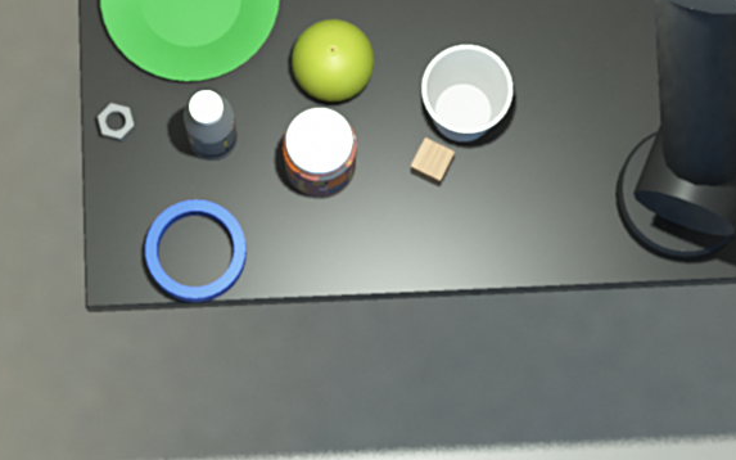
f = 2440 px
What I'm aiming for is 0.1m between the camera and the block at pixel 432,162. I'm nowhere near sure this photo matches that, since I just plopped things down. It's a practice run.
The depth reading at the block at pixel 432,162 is 2.38m.
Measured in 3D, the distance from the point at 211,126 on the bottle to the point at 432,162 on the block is 0.23m.
